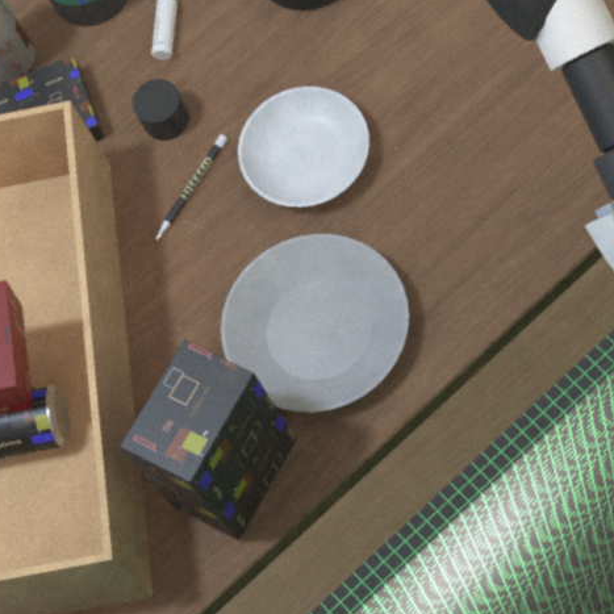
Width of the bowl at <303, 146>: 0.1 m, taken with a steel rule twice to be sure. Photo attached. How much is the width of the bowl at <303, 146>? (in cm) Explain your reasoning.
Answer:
Actual size ≈ 10.0 cm (as stated)
Answer: 10.0 cm
